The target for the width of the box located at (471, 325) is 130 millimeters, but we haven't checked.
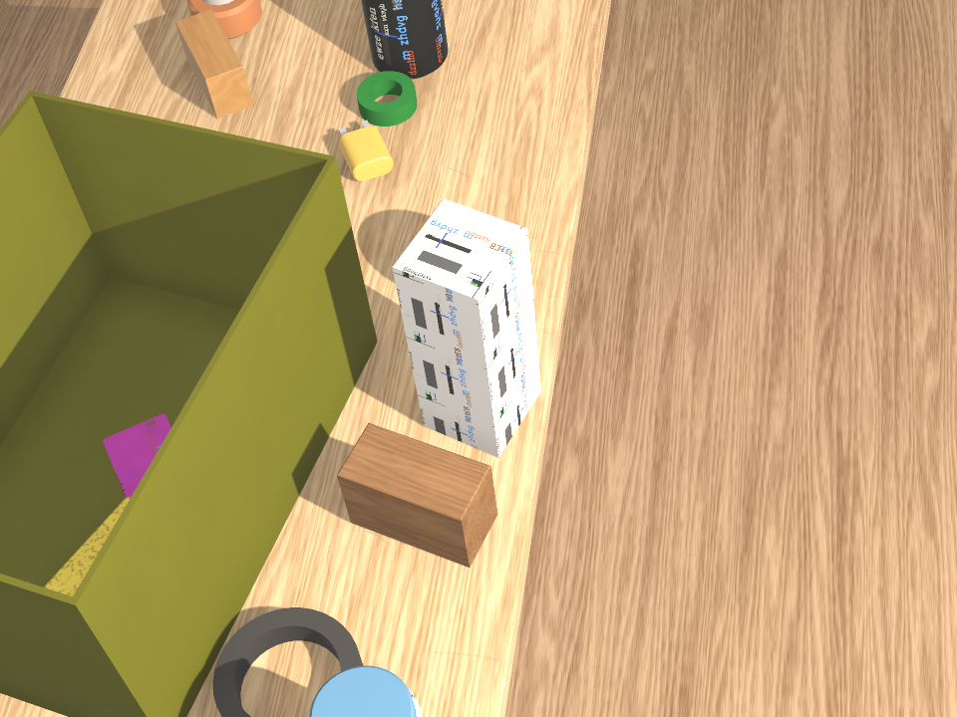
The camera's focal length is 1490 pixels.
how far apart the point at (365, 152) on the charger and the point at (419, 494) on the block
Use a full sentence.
The distance from the point at (365, 152) on the charger to the point at (419, 494) on the block is 406 millimeters.
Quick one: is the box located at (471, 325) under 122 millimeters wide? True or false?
true
